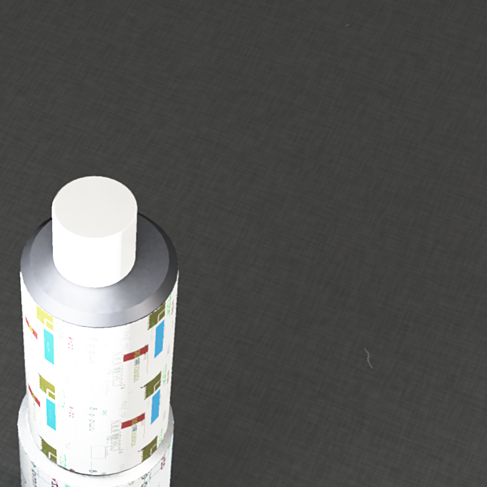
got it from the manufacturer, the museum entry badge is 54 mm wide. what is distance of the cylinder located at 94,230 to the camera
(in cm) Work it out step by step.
Physical span ≈ 3.3 cm
Edge pixels: (53, 231), (135, 231)
Span in pixels = 135 - 53 = 82 px
Focal length ≈ 1660 px
Distance from the camera = focal length * physical span / span in pixels = 1660 * 3.3 / 82 = 66.8 cm
